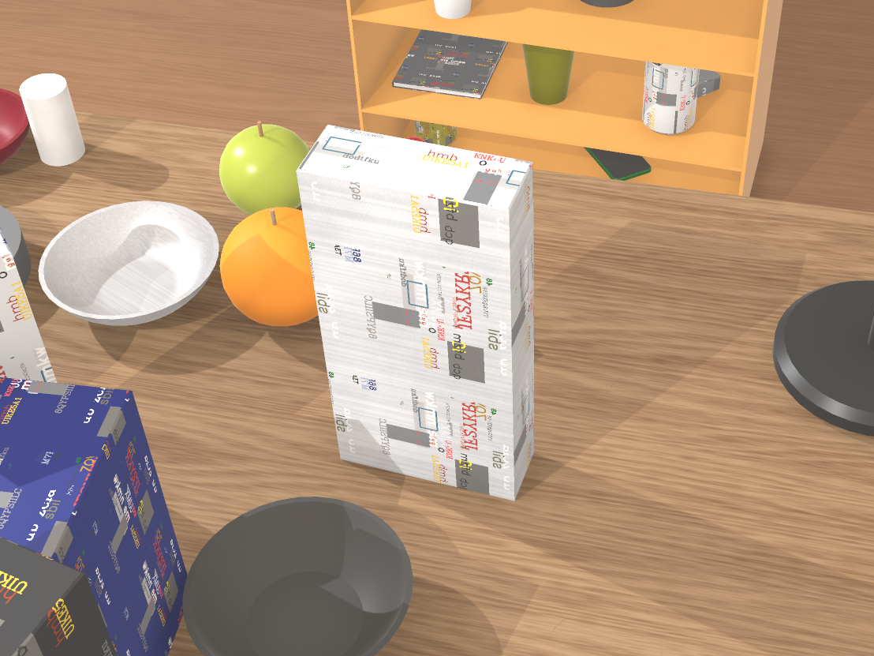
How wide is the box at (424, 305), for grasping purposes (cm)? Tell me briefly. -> Around 10.4 centimetres, I'd say.
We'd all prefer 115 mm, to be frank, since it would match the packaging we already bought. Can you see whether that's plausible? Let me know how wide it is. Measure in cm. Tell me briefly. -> Close to 10.4 centimetres.
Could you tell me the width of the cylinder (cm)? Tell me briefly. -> The cylinder: about 2.9 centimetres.
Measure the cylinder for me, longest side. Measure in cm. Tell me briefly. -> Approximately 6.1 centimetres.
